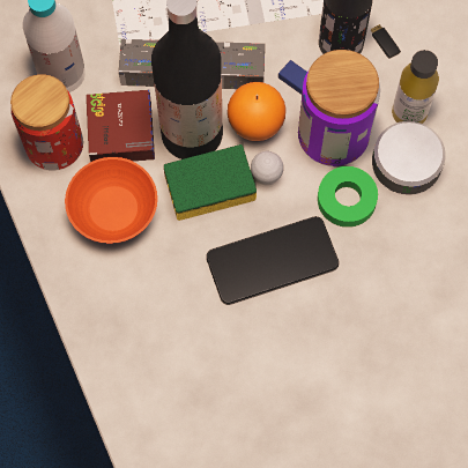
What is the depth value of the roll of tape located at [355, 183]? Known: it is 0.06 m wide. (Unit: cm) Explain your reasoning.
True size: about 6.0 cm (as stated)
Edge pixels: (318, 197), (377, 197)
Apparent size = 377 - 318 = 59 px
Focal length: about 1200 px
Distance = focal length * true size / apparent size = 1200 * 6.0 / 59 = 122.0 cm
